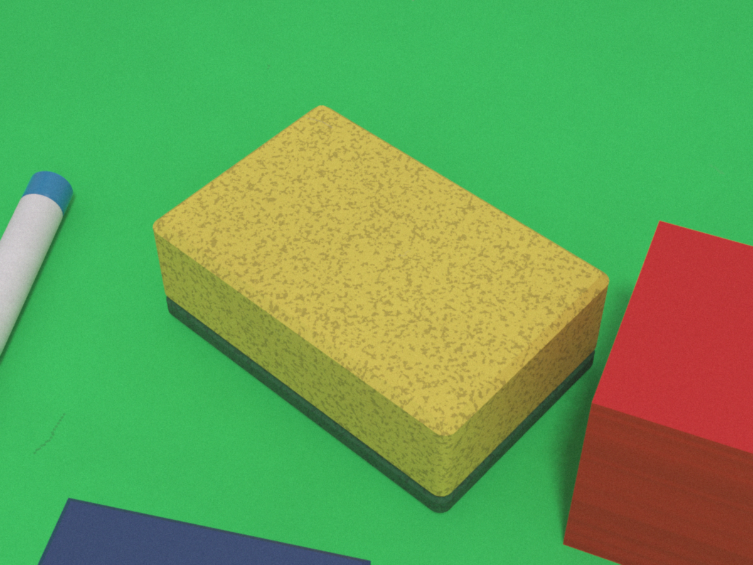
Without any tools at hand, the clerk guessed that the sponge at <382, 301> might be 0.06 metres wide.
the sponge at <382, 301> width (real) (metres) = 0.07
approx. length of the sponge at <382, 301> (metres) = 0.1
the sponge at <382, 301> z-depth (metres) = 0.3
